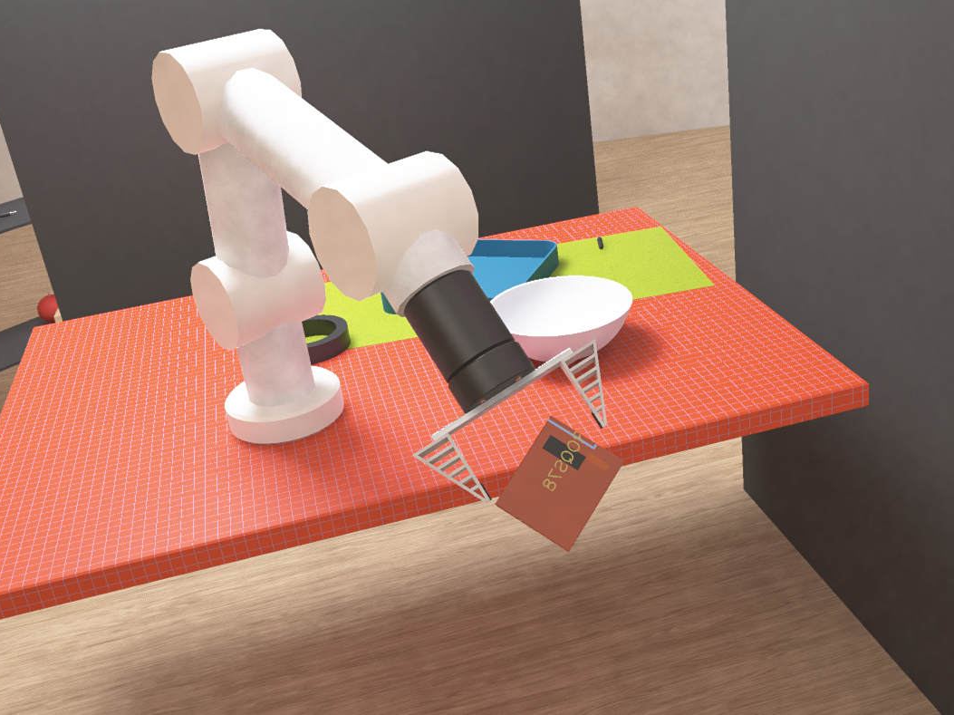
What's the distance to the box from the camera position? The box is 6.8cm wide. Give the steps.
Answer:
Physical size ≈ 6.8 cm (from the question)
Edges: (523, 460), (596, 506)
Apparent size = sqrt((596 - 523)^2 + (506 - 460)^2) = 86 px
Focal length ≈ 1090 px
Depth = focal length * physical size / apparent size = 1090 * 6.8 / 86 = 86.2 cm
